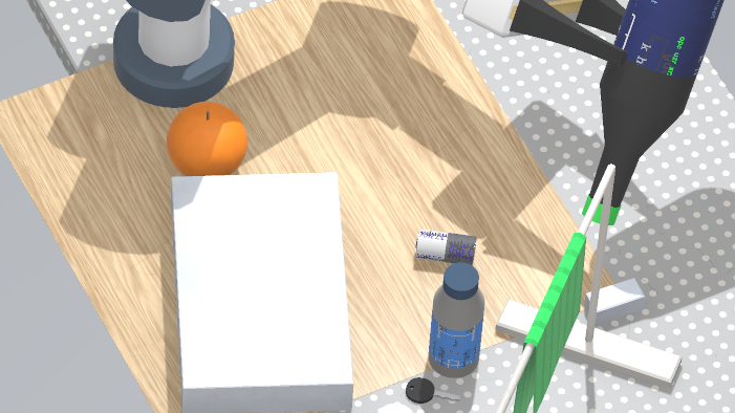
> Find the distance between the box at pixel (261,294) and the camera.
4.64 meters
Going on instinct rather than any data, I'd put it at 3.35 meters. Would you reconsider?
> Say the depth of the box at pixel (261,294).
4.64 meters
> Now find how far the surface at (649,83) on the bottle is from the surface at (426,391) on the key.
0.33 meters
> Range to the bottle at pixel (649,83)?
4.56 meters
